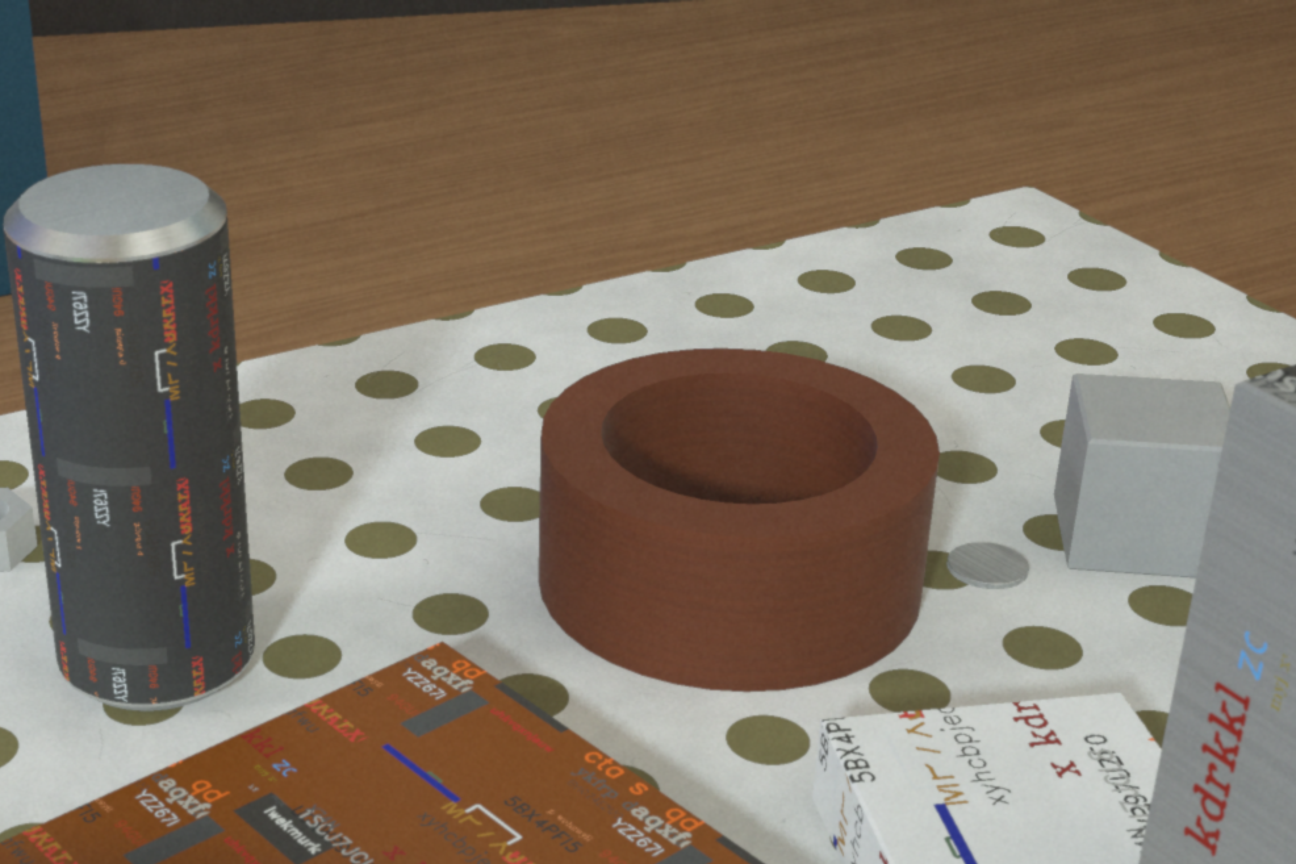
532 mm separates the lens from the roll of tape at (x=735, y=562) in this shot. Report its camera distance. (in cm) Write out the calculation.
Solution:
Distance from the camera ≈ 53.2 cm (given)
No estimate is needed, so the answer is 53.2 cm.
